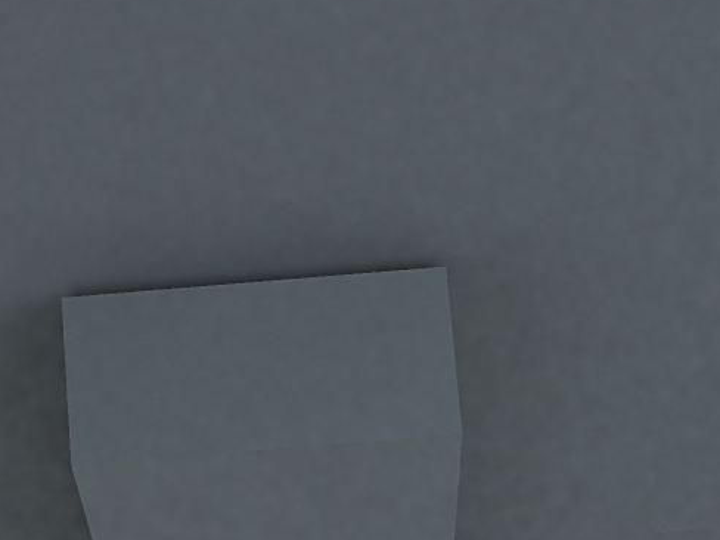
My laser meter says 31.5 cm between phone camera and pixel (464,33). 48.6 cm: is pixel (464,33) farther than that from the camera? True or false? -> false
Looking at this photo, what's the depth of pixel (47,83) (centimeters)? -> 31.8 cm
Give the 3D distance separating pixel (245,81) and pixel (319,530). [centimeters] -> 8.6 cm
